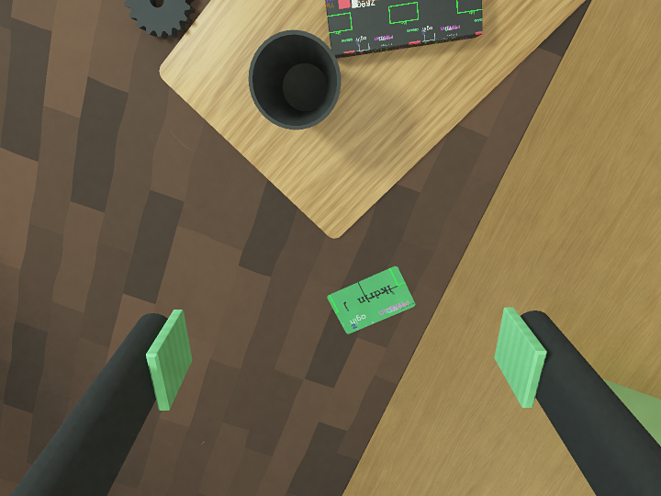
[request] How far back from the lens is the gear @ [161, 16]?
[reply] 37 centimetres
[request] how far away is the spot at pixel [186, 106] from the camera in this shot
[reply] 40.6 centimetres
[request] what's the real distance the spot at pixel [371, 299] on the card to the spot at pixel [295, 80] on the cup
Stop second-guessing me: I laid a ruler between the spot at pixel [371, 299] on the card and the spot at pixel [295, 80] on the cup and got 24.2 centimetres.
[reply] 24.2 centimetres
